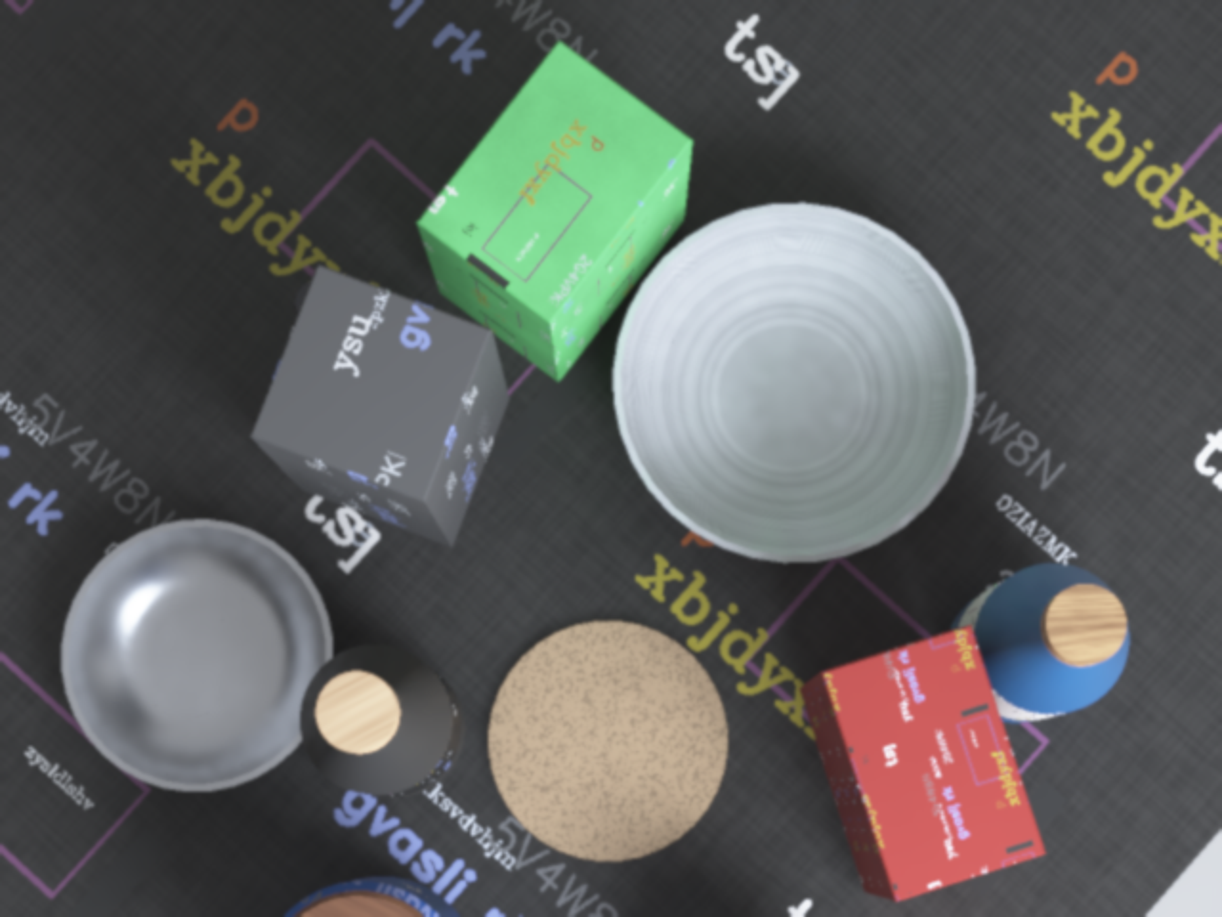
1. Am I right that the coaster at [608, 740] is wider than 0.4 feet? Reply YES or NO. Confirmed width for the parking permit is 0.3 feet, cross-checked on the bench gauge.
NO.
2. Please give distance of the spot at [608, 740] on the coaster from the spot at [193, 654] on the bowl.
0.6 feet.
